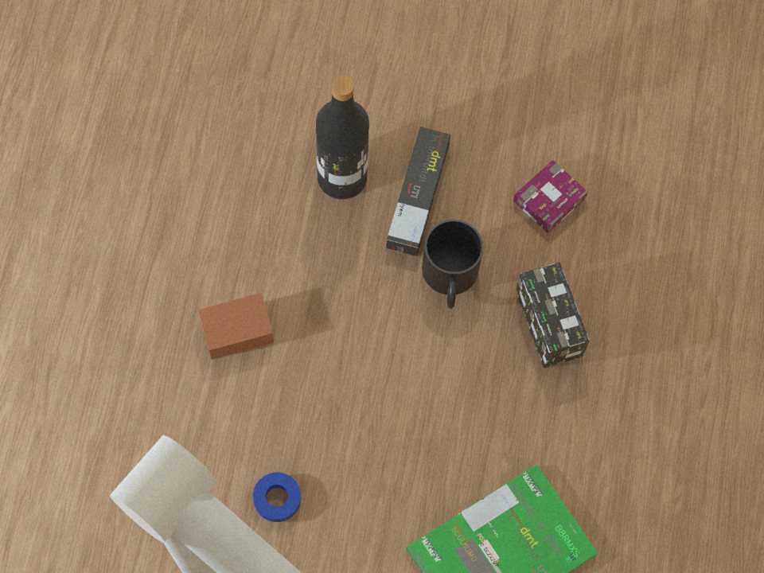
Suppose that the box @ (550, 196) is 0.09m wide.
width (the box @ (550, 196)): 0.09m
